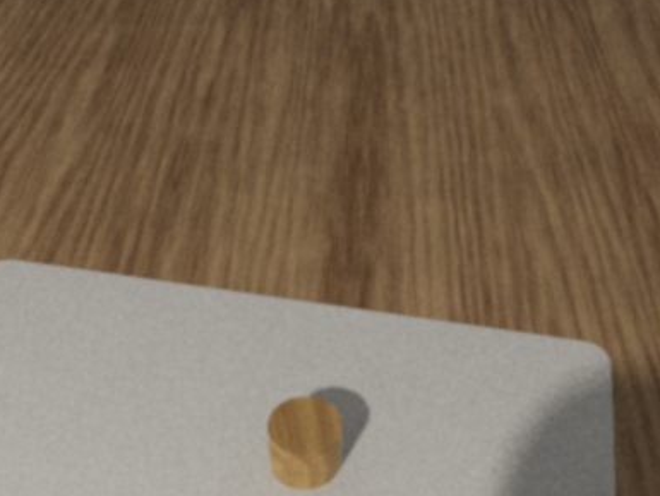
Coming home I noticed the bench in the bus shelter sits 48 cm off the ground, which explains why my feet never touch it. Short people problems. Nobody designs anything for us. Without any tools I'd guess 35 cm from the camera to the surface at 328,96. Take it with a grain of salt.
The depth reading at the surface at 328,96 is 53 cm.
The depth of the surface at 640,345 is 37 cm.
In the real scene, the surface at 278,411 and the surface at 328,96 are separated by 25 cm, point to point.
